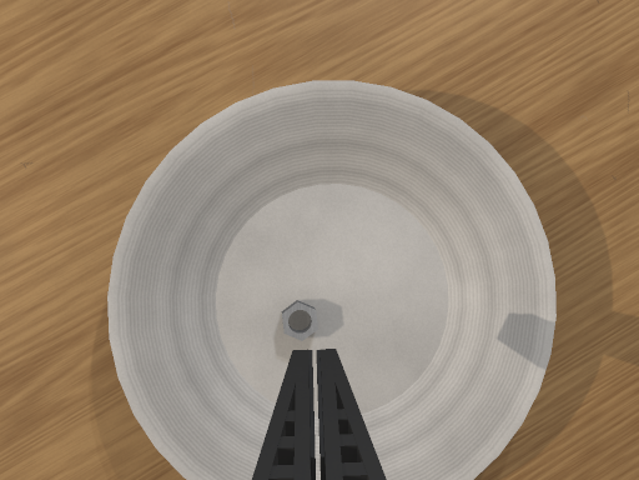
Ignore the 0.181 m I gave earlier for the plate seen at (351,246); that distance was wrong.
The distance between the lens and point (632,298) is 0.235 m.
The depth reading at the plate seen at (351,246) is 0.22 m.
